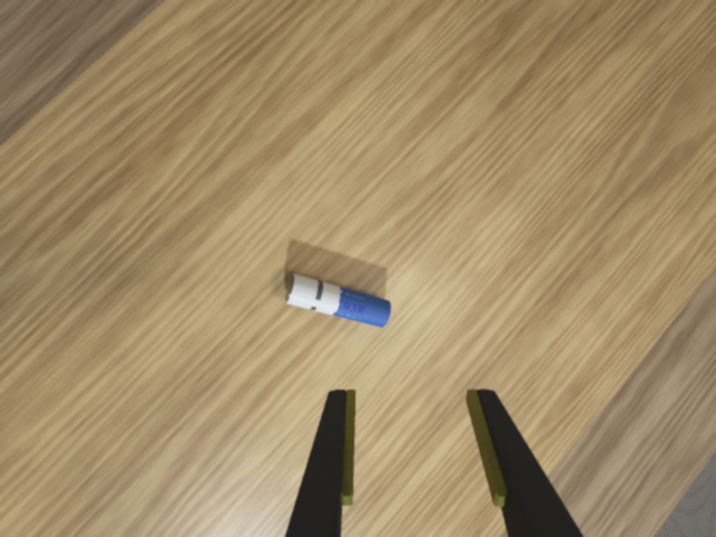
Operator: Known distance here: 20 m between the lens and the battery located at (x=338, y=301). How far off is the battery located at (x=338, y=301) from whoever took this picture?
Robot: That 20 m doesn't fit this picture. I'd estimate 20 centimetres.
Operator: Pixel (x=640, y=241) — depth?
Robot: It's roughly 27 centimetres from the lens.
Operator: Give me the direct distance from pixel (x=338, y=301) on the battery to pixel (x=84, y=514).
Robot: Around 15 centimetres.
